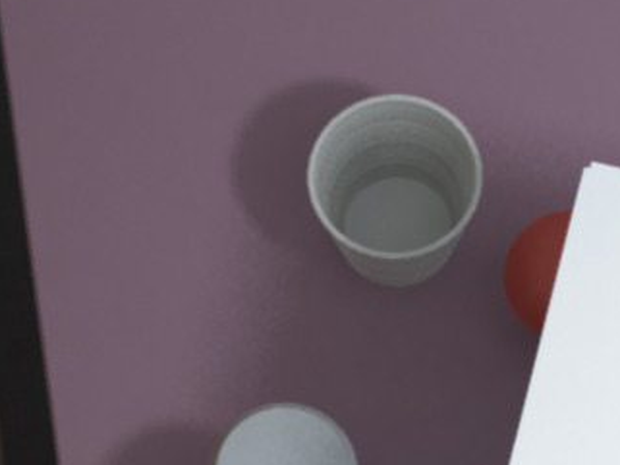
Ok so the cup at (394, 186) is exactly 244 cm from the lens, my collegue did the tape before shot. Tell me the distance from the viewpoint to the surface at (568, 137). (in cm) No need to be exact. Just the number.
245
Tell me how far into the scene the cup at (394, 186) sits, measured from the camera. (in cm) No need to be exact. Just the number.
244
